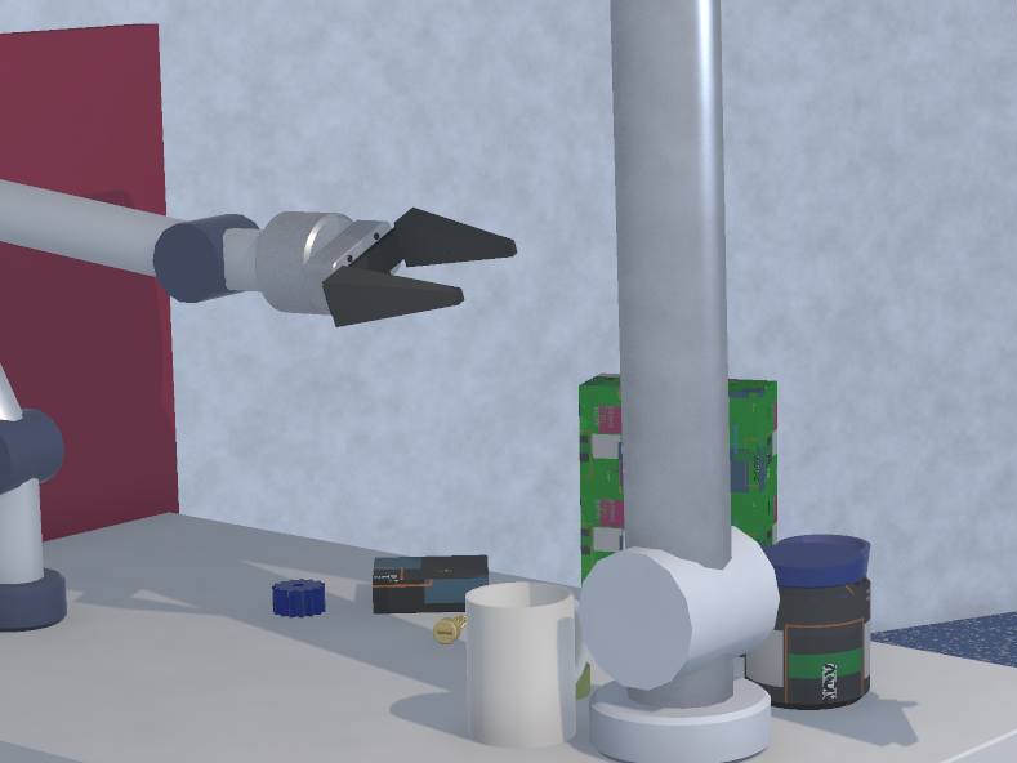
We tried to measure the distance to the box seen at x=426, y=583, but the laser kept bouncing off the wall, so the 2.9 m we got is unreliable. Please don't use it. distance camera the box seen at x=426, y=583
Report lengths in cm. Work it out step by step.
Physical size ≈ 9.0 cm
Edge pixels: (372, 585), (488, 583)
Size in pixels = √((488 − 372)² + (585 − 583)²) = 116 px
Focal length ≈ 3040 px
Distance from the camera = focal length × physical size / size in pixels = 3040 × 9.0 / 116 = 235.9 cm
